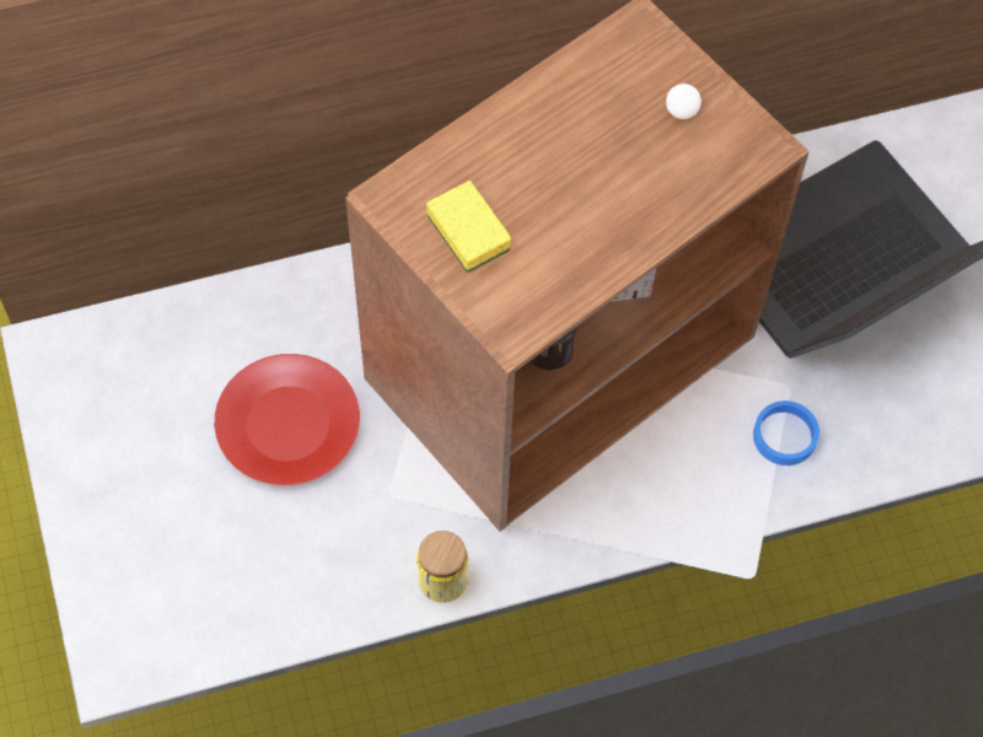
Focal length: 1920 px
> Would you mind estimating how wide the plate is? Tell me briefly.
Roughly 0.21 m.
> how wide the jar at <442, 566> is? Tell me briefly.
Probably around 0.07 m.
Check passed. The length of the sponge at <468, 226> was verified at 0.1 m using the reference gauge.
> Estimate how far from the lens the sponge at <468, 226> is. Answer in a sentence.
That's 2.28 m.
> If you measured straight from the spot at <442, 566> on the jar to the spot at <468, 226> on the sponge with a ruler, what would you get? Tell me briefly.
Straight line: 0.5 m.
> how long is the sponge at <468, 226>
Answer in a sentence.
It's 0.1 m long.
